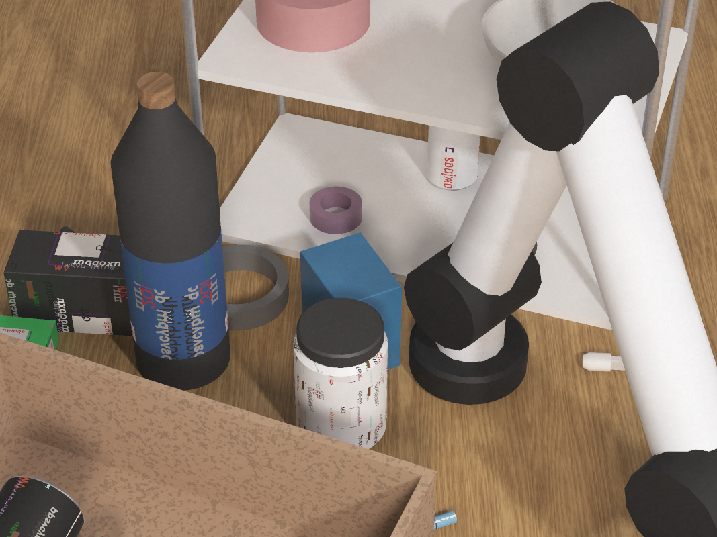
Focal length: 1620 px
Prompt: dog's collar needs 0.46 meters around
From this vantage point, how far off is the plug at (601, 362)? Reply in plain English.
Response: About 1.48 meters from the camera.

